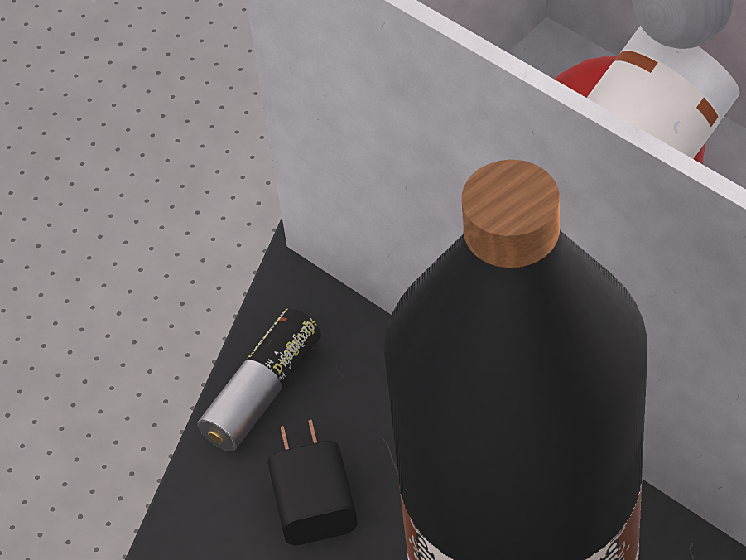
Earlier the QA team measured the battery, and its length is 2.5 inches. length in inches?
I'll go with the given 2.5 inches.
